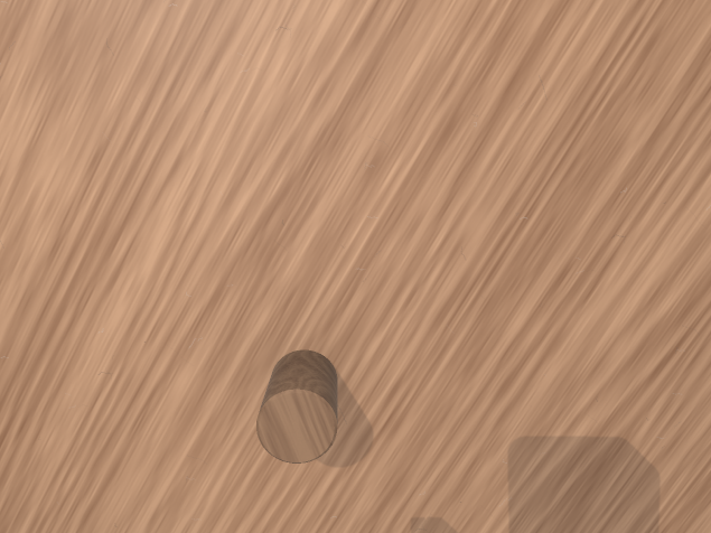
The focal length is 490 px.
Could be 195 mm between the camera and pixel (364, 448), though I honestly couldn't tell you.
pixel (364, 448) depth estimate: 228 mm
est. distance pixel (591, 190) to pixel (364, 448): 152 mm
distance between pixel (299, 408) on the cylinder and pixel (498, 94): 146 mm
